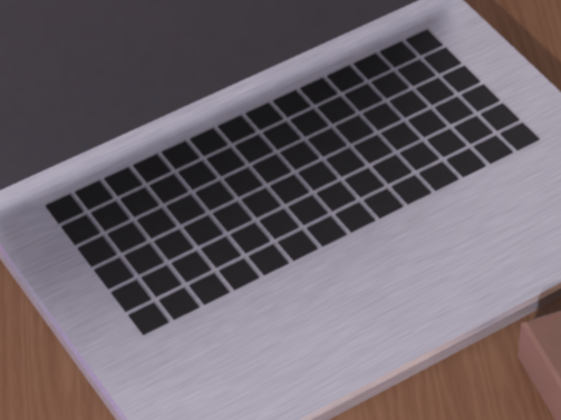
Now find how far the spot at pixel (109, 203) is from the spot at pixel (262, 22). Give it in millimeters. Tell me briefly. Around 141 millimeters, point to point.
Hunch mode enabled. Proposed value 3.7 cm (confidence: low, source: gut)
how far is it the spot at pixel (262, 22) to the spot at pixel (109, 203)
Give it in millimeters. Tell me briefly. My estimate is 141 millimeters.
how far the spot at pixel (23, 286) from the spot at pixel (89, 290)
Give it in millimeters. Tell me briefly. I get 38 millimeters.
